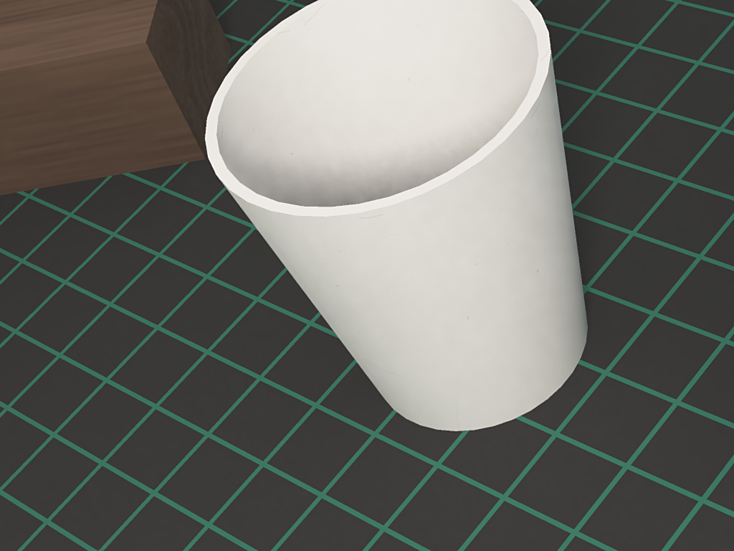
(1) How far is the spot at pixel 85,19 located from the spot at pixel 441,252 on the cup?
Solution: 21.1 cm
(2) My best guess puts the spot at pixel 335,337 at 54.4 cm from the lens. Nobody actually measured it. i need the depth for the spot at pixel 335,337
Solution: 52 cm
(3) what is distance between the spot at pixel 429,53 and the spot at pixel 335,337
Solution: 9.3 cm
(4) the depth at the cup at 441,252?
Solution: 42 cm
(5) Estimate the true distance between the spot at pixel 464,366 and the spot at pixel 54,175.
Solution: 21.1 cm
